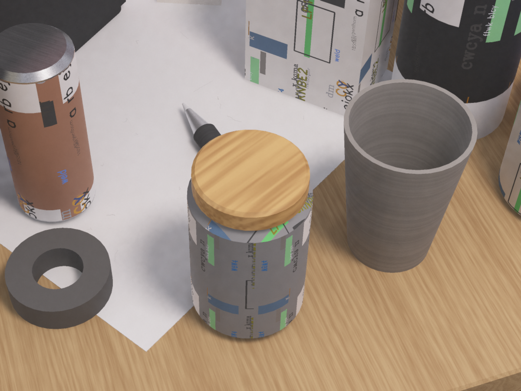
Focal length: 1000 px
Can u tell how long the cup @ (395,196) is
approx. 125 mm

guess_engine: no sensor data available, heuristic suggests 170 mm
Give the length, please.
approx. 125 mm

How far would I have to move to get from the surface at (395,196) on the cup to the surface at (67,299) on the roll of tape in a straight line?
approx. 209 mm

